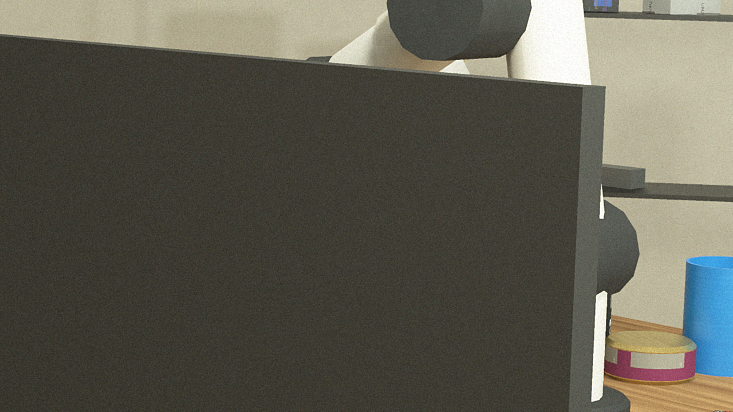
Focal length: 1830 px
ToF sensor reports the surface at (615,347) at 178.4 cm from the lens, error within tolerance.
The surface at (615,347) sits 178.4 cm from the camera.
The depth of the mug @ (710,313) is 181.7 cm.
